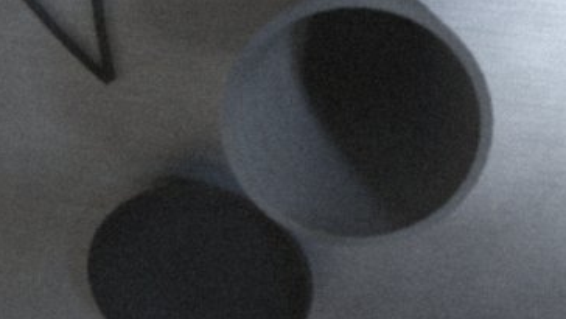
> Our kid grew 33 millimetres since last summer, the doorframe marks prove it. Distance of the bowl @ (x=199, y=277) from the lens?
304 millimetres
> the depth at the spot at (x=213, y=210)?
286 millimetres
